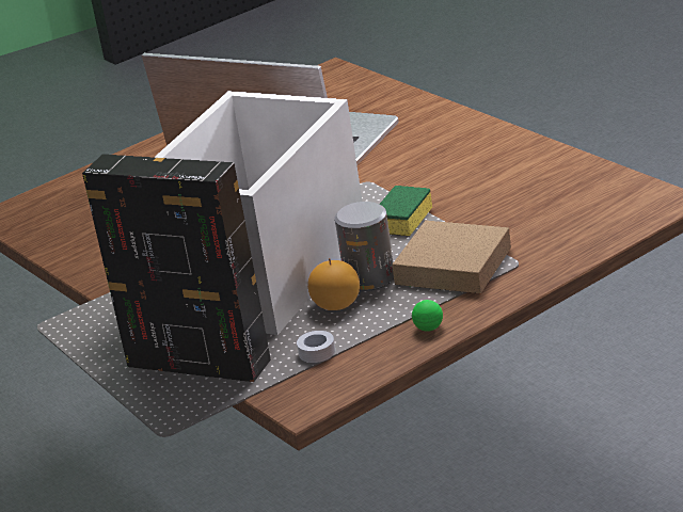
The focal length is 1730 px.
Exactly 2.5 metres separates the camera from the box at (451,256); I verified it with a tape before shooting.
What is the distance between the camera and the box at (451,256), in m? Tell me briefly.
Depth: 2.5 metres.
